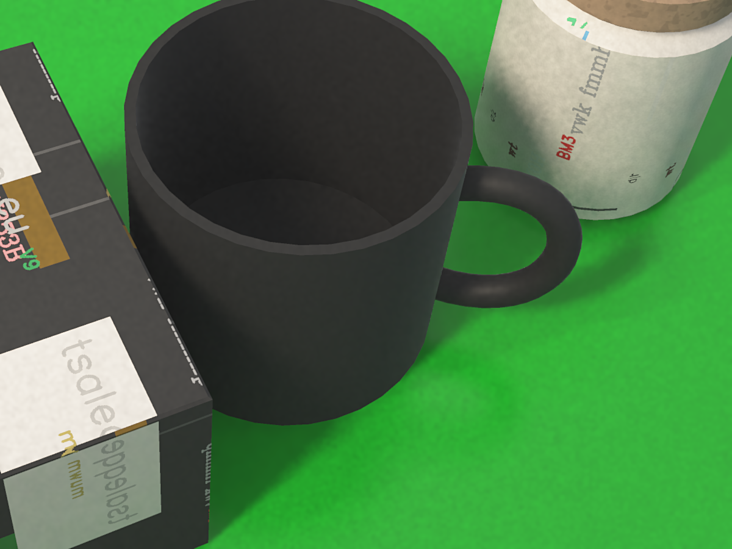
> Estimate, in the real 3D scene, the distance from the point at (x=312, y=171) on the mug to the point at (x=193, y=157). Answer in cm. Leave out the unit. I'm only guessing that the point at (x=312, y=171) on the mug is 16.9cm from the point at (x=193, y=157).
4.3
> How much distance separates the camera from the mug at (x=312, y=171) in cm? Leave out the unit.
47.7
